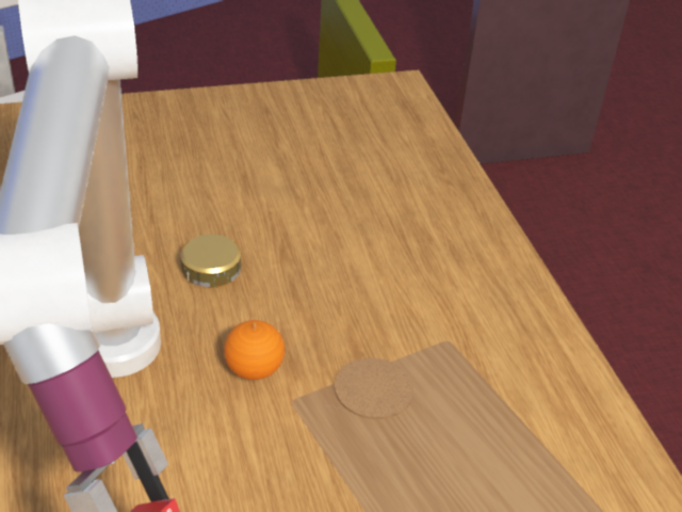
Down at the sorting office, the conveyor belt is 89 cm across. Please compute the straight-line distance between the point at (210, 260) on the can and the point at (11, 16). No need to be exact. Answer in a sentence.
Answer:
My estimate is 238 cm.
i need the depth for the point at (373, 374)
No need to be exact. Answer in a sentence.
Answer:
I'd say 124 cm.
